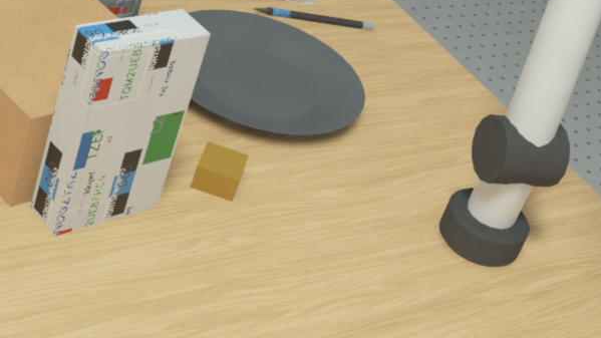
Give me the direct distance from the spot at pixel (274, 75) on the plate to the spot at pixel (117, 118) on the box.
348 mm.
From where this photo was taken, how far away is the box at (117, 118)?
952 mm.
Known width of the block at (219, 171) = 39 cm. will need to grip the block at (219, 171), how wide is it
About 39 mm, going by the photo. Is 39 cm a typo?
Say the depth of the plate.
1289 mm.
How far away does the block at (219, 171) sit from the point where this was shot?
1087 mm.
